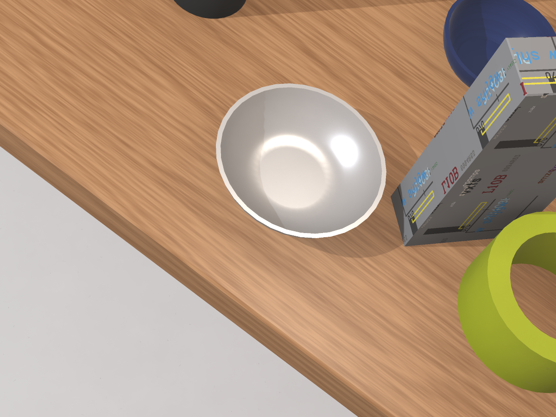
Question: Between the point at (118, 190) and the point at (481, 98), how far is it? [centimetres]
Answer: 23.4 centimeters

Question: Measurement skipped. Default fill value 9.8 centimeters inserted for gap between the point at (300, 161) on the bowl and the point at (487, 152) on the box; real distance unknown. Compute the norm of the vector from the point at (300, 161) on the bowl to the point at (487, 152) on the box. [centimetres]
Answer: 15.2 centimeters

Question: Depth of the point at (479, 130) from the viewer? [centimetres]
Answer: 67.4 centimeters

